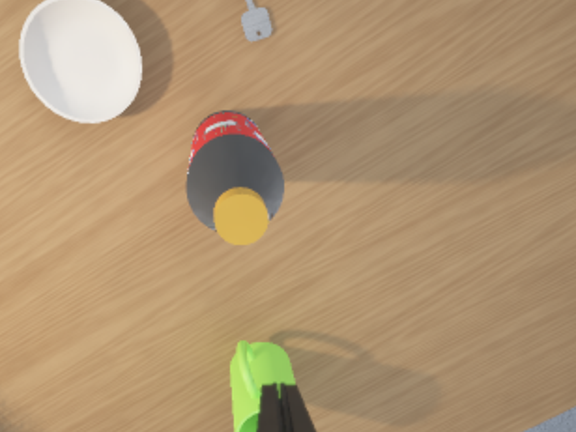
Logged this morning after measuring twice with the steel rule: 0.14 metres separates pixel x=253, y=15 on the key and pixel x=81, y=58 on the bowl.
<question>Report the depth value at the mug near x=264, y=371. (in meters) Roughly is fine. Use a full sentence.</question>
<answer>Along the camera's viewing axis, the mug near x=264, y=371 is 0.45 metres out.</answer>
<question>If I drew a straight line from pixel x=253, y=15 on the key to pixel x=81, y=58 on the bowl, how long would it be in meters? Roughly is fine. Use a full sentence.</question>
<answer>The vector from pixel x=253, y=15 on the key to pixel x=81, y=58 on the bowl has a length of 0.14 metres.</answer>
